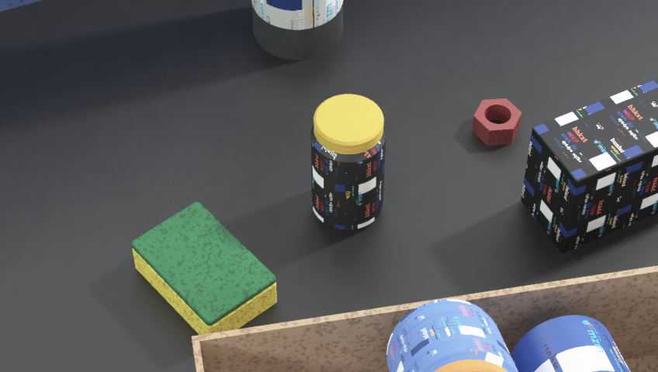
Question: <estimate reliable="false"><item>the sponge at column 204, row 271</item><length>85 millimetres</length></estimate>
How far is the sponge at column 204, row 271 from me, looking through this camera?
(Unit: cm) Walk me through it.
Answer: True size: about 11.4 cm
Edges: (159, 224), (251, 320)
Size in the image = sqrt((251 - 159)^2 + (320 - 224)^2) = 133 px
Focal length: about 1420 px
Depth = focal length * true size / size in the image = 1420 * 11.4 / 133 = 121.7 cm
